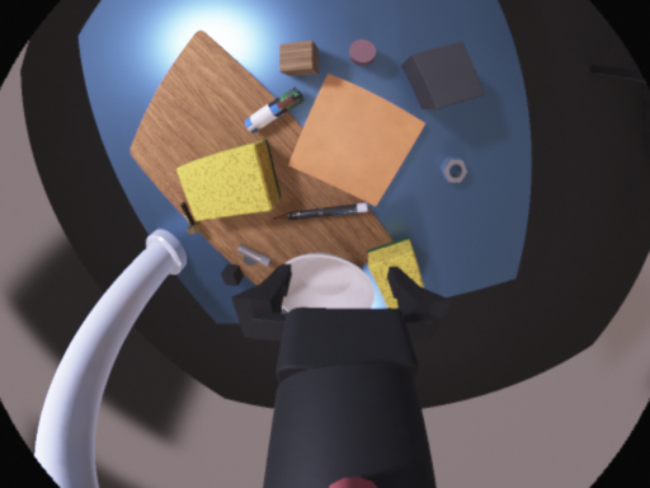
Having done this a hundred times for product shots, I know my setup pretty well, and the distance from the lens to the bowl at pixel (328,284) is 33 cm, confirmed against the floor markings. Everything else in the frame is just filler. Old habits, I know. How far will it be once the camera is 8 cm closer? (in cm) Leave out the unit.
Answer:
25
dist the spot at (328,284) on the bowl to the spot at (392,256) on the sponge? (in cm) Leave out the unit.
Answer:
11.5
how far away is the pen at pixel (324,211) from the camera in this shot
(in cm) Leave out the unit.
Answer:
25.8
